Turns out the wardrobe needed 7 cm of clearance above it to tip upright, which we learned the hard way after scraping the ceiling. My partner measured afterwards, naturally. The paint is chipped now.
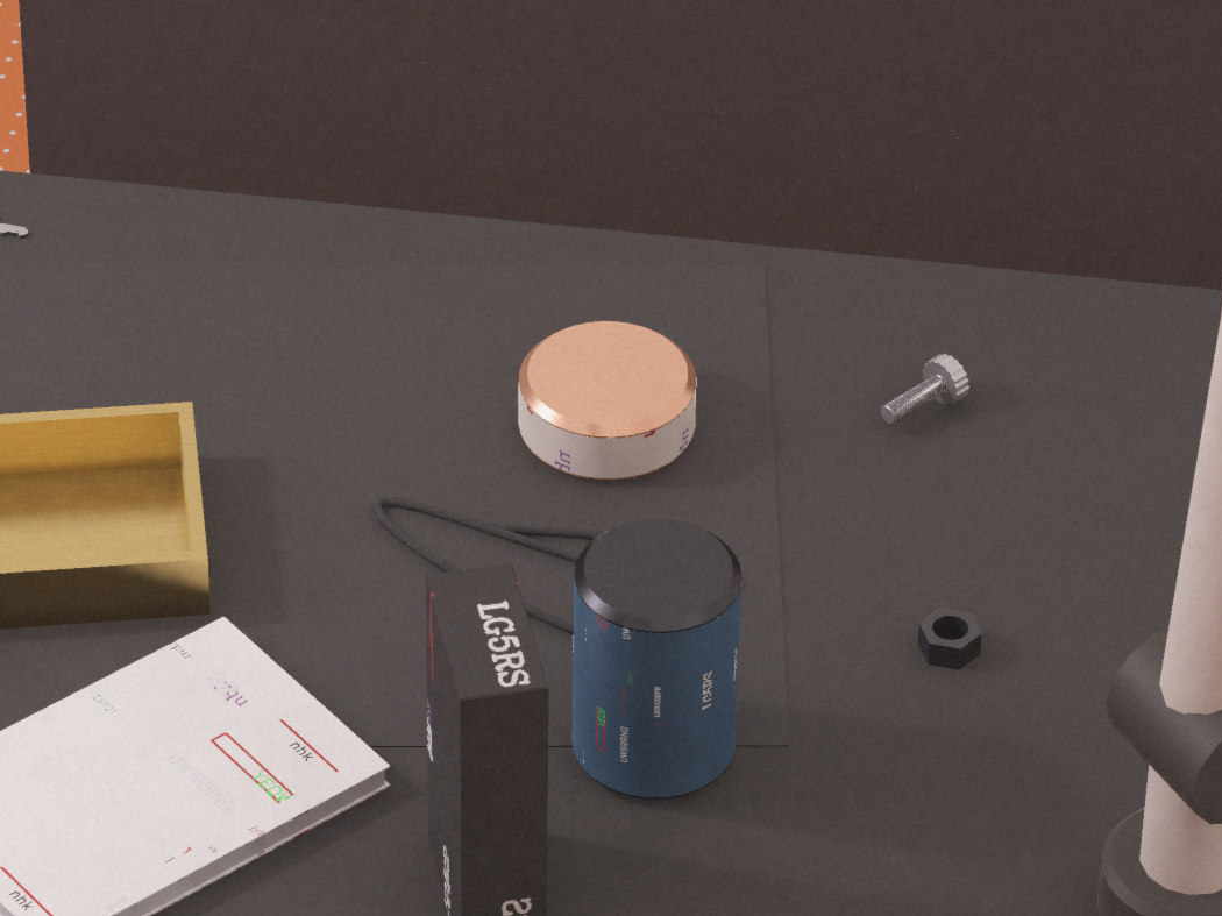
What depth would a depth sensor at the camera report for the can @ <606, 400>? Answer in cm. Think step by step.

Real span ≈ 8.4 cm
Endpoints: (519, 400), (695, 400)
Apparent span = 695 - 519 = 176 px
Focal length ≈ 5950 px
Depth = focal length · real span / apparent span = 5950 · 8.4 / 176 = 284.0 cm
